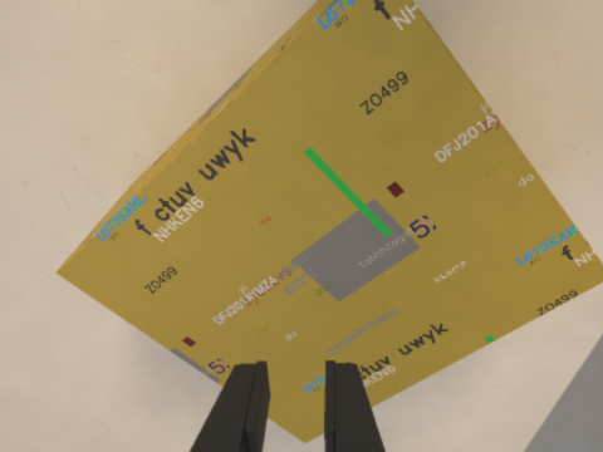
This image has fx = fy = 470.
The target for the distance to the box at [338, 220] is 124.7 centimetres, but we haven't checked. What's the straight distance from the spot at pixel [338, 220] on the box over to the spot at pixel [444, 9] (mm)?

116 mm

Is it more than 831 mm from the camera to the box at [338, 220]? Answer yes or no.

No

